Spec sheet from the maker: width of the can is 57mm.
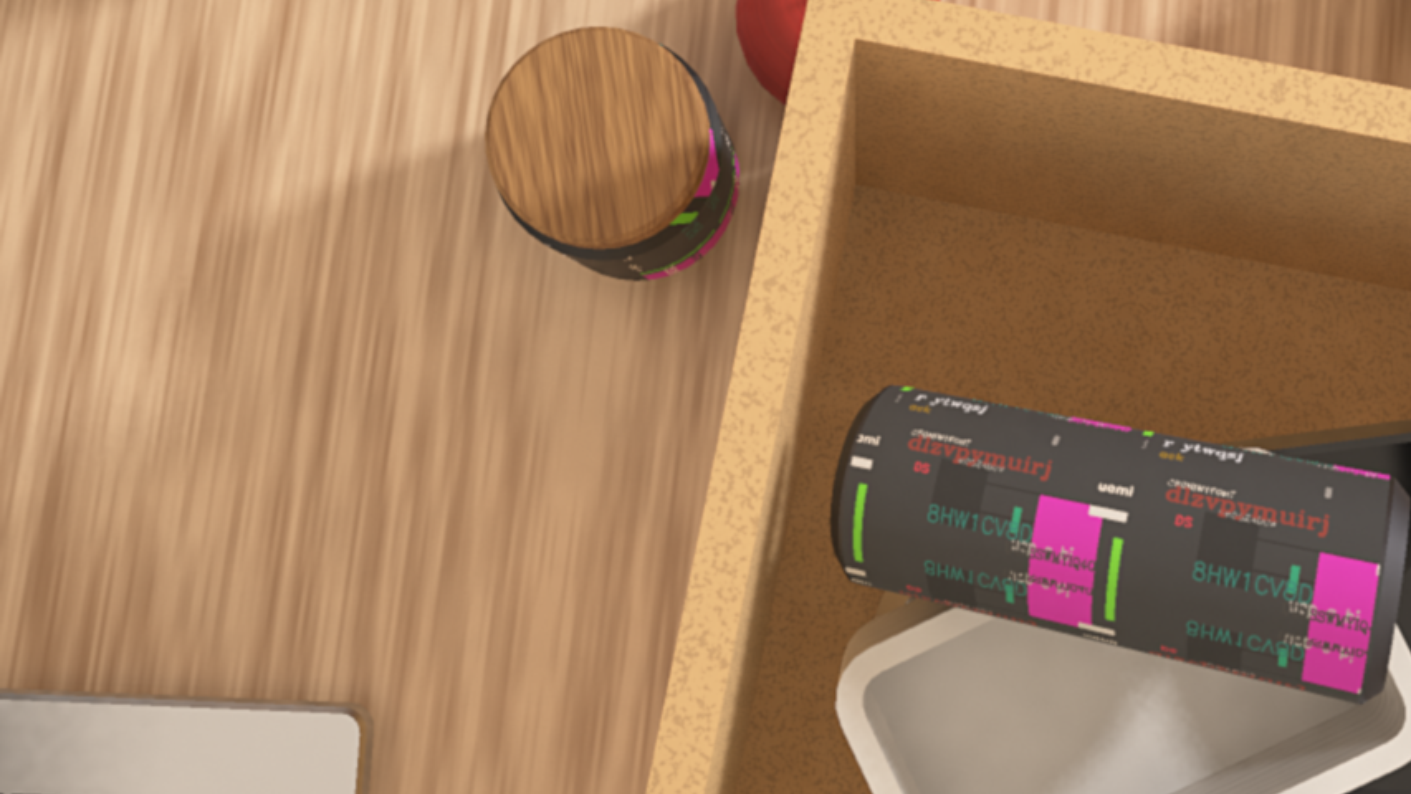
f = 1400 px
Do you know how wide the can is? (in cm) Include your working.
Physical span = 5.7 cm (your figure)
So the width is 5.7 cm.
